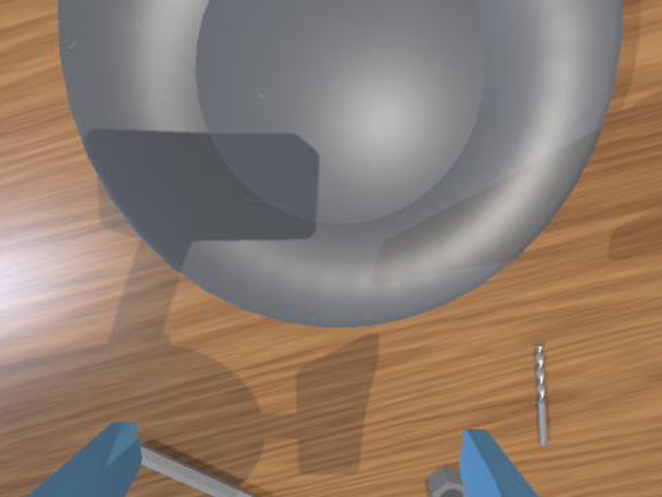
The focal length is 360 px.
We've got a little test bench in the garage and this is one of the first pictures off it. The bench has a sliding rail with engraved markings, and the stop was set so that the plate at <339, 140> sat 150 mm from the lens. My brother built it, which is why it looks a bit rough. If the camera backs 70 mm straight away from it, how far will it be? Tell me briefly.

Going by the figure you gave, it's 220 mm.

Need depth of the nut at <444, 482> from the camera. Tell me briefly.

The camera is 191 mm from the nut at <444, 482>.

